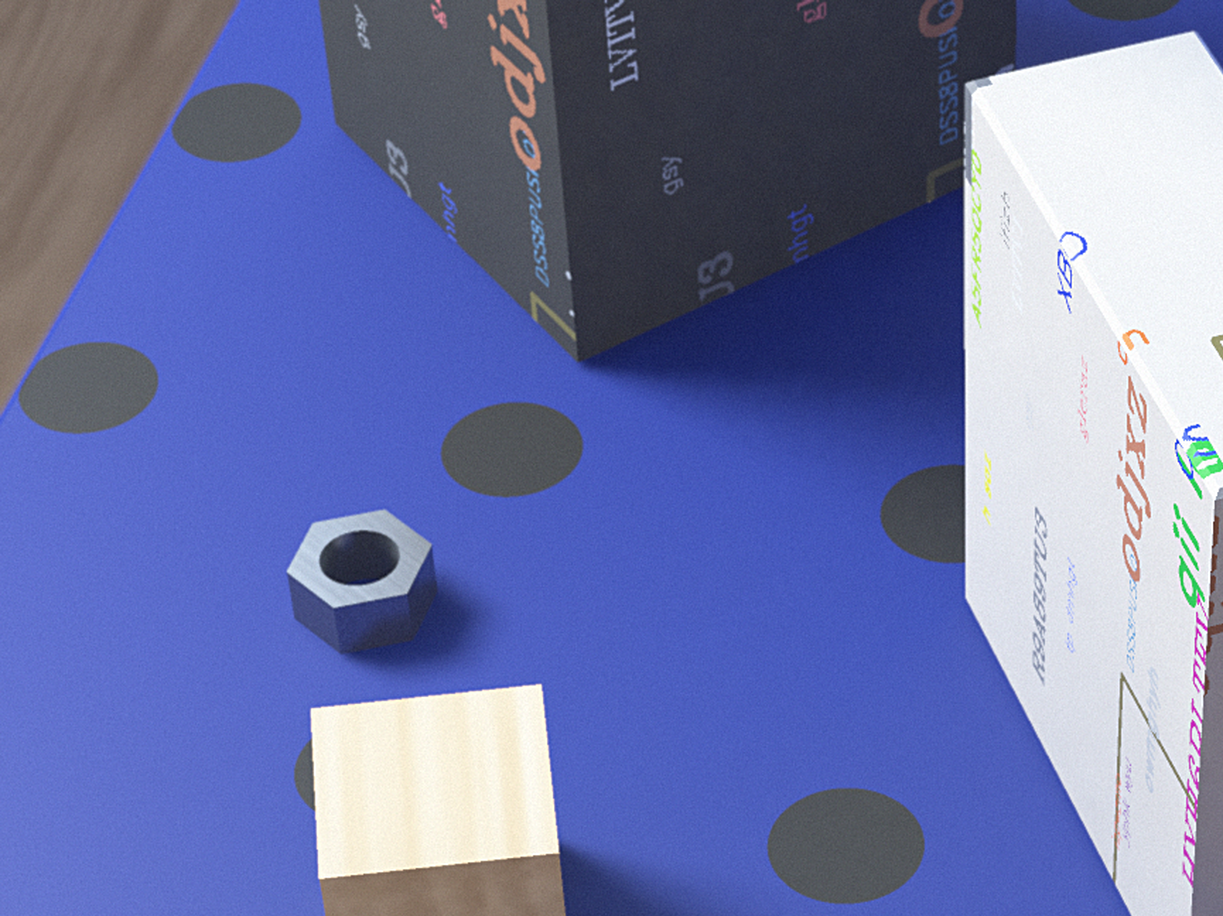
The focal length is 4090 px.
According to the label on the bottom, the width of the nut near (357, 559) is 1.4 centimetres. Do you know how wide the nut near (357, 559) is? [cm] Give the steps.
Real size: about 1.4 cm (as stated)
So the width is 1.4 cm.
